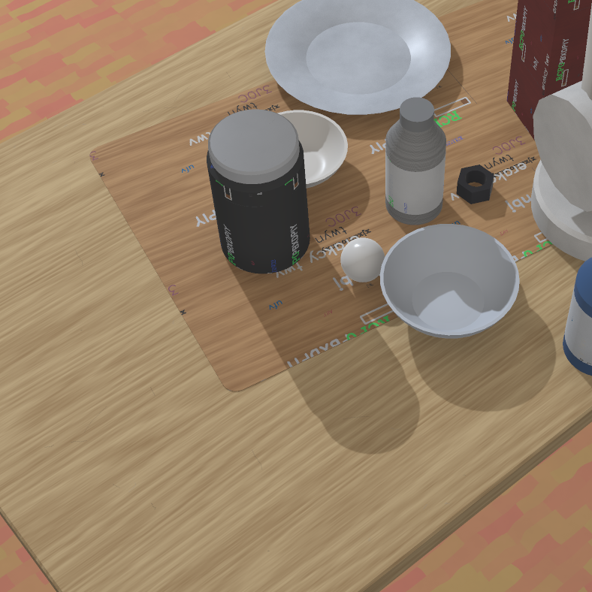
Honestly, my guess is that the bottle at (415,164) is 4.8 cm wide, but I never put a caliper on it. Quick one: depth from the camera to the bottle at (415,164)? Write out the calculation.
True span ~ 5.3 cm
Edges: (385, 161), (445, 161)
Span in pixels = 445 - 385 = 60 px
Focal length ~ 1220 px
Distance from the camera = focal length * true span / span in pixels = 1220 * 5.3 / 60 = 107.8 cm
